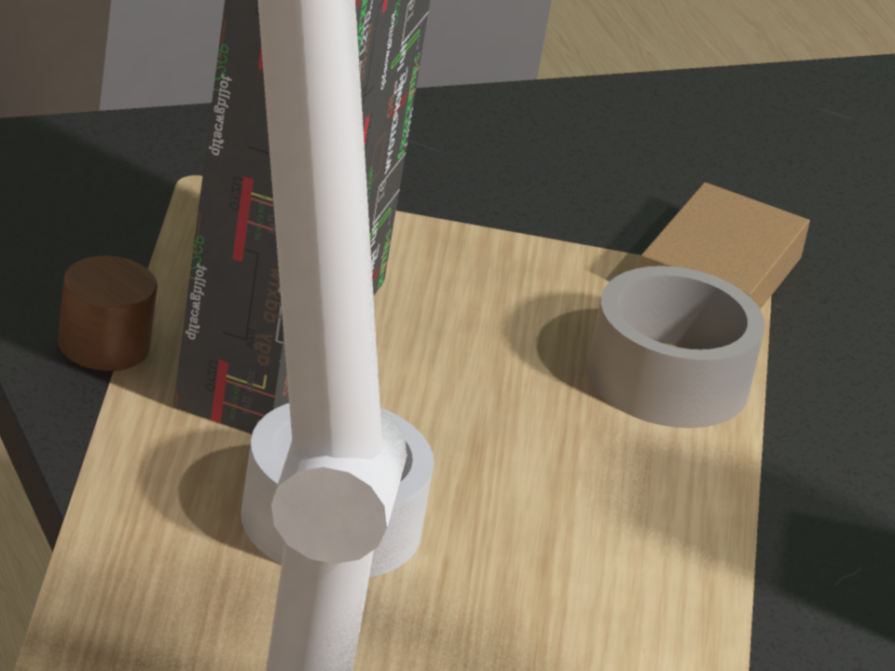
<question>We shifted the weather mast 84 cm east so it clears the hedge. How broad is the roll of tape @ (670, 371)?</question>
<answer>Somewhere near 9 cm.</answer>
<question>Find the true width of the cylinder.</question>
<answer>About 5 cm across.</answer>
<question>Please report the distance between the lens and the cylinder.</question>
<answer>Somewhere near 202 cm.</answer>
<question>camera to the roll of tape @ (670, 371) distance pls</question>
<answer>The depth is 205 cm.</answer>
